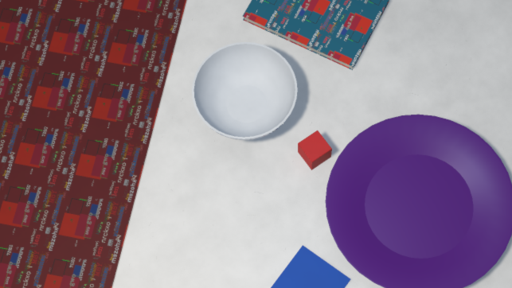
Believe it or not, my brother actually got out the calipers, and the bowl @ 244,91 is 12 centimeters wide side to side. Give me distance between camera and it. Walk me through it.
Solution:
True size = 12.0 cm (from the question)
Endpoints: (192, 91), (296, 91)
Size in pixels = 296 − 192 = 104 px
Focal length ≈ 840 px
Distance = focal length × true size ÷ size in pixels = 840 × 12.0 ÷ 104 = 96.9 cm
